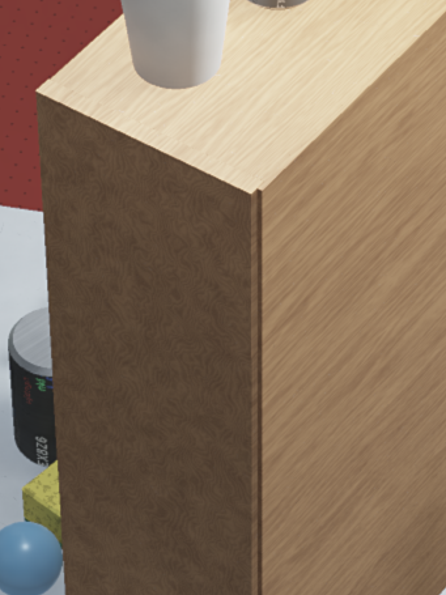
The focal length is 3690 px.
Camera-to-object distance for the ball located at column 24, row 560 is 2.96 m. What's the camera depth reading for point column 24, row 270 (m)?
3.28 m.

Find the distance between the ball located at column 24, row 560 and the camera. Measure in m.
2.96 m.

